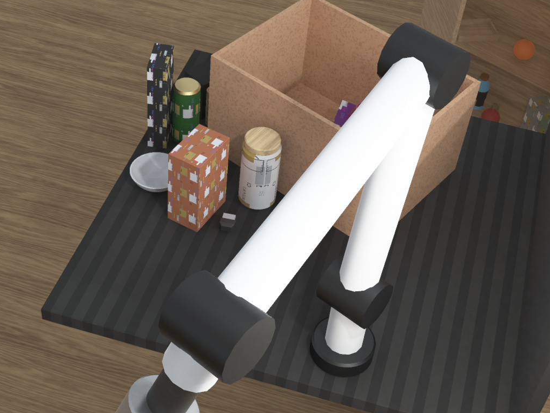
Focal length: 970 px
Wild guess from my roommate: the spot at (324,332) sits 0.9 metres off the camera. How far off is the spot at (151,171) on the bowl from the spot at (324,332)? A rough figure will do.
Approx. 0.5 metres.
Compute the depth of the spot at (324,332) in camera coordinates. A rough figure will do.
Approx. 1.6 metres.
